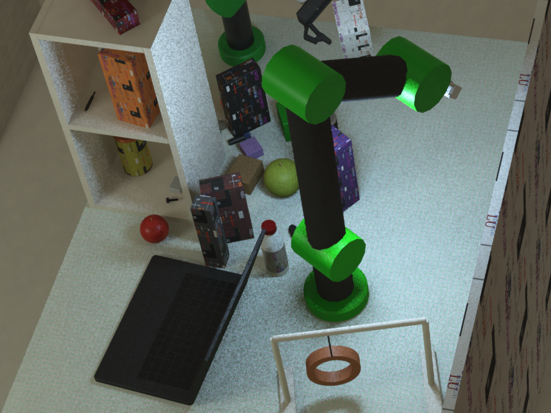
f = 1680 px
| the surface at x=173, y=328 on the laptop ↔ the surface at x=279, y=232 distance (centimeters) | 29 |
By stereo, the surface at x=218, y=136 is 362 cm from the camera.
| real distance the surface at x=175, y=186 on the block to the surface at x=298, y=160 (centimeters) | 63 |
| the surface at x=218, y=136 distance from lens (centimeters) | 362 |
